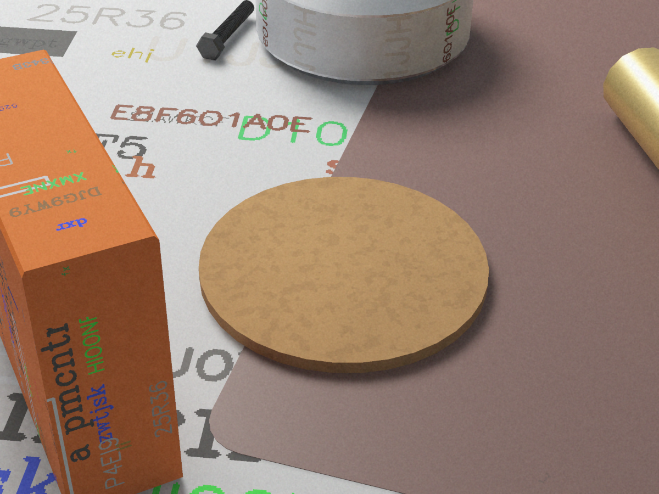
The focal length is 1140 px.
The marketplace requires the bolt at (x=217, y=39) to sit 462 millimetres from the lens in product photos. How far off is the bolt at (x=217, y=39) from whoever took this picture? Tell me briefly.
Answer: 436 millimetres, roughly.
